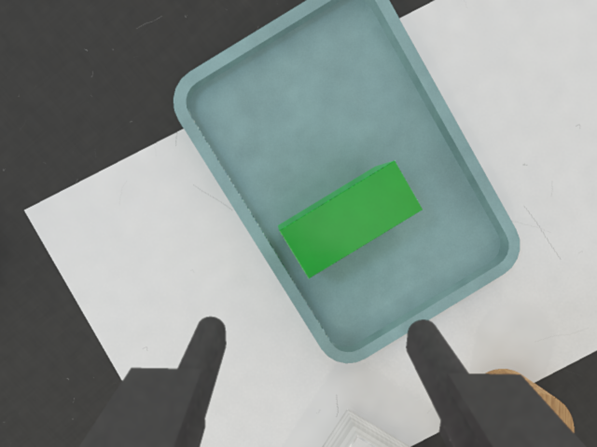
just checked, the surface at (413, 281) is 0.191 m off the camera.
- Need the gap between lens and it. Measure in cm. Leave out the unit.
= 19.1
